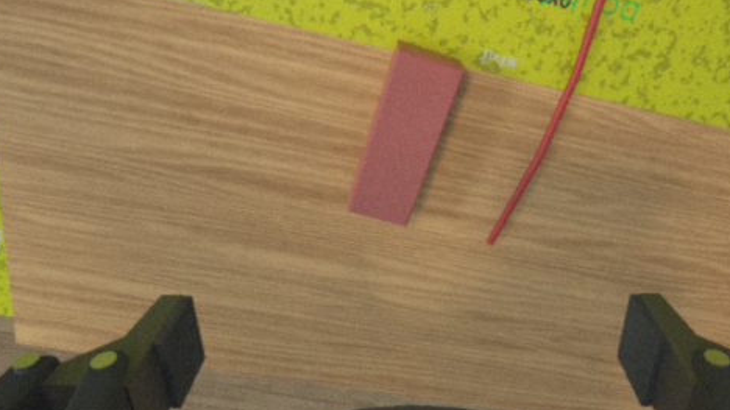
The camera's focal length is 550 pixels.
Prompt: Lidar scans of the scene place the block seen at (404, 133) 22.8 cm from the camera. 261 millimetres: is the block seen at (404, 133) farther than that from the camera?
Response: no

